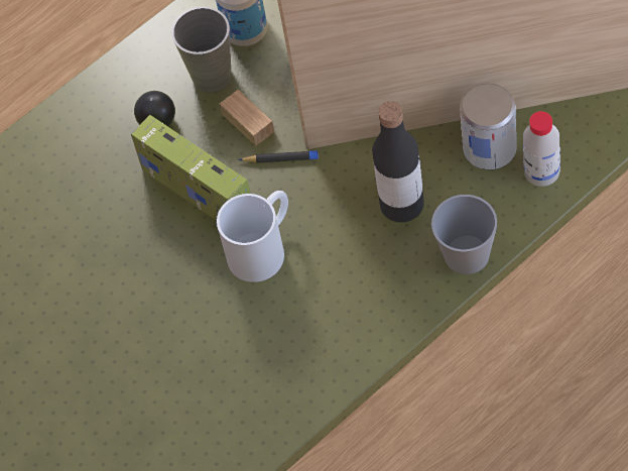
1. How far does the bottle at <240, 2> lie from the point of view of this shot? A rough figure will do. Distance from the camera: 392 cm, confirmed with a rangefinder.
392 cm
